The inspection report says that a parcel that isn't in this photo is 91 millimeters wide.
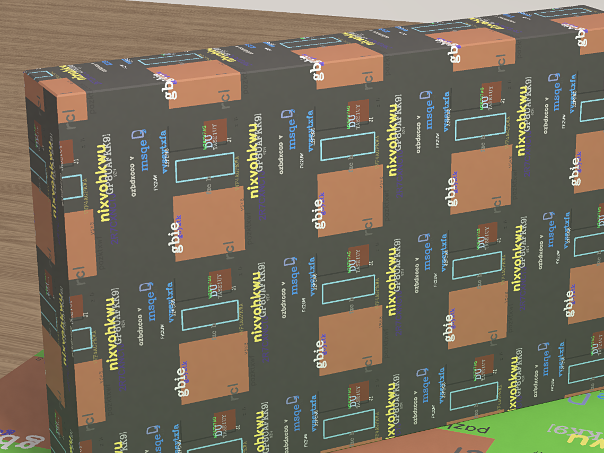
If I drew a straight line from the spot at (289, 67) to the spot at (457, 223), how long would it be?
126 millimeters
